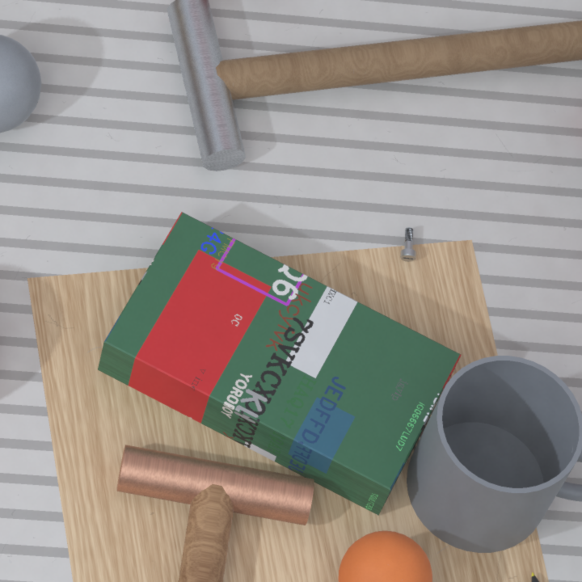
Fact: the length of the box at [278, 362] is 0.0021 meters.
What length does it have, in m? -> About 0.18 meters, going by the photo. Is 0.0021 meters a typo?
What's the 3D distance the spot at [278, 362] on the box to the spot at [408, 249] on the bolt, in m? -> 0.13 meters
